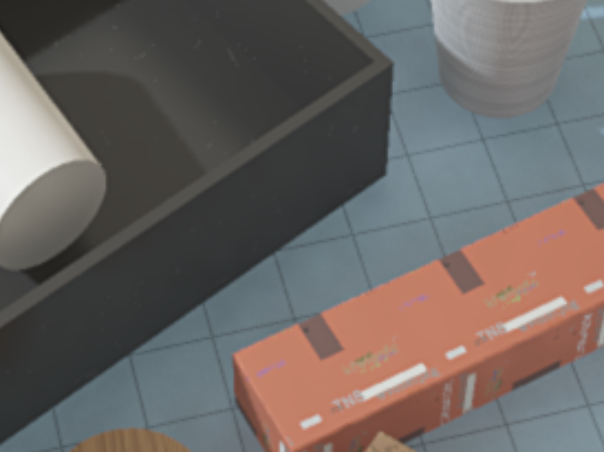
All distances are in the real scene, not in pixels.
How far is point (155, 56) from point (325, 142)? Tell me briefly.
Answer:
I get 0.124 m.
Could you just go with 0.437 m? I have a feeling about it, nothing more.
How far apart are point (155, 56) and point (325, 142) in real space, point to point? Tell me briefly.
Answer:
Roughly 0.124 m in a straight line.
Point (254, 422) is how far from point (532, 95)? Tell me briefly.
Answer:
It comes to 0.197 m.
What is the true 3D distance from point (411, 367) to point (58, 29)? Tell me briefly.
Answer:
They're about 0.248 m apart.
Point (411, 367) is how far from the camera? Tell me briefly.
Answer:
The camera is 0.765 m from point (411, 367).
